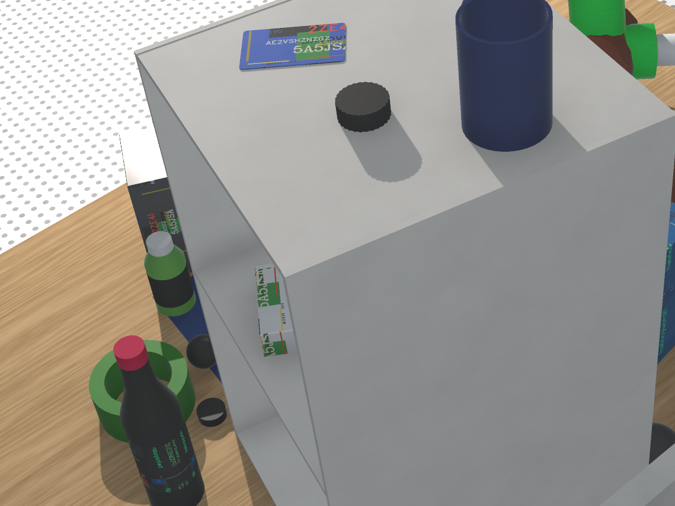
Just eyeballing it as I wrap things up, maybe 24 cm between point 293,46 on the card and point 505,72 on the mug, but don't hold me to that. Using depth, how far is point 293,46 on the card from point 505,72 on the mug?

23.4 cm

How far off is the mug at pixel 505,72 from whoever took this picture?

90.9 cm

